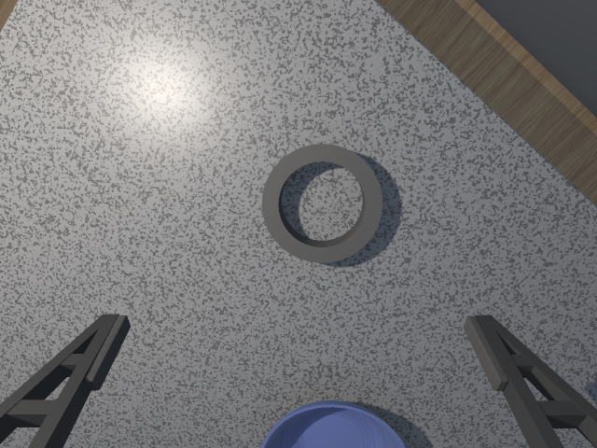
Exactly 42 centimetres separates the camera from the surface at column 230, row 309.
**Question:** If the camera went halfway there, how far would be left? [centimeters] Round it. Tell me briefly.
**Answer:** Going by the figure you gave, it's 21 centimetres.

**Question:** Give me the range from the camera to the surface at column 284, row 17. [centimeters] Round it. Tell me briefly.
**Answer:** The surface at column 284, row 17 is at a depth of 35 centimetres.

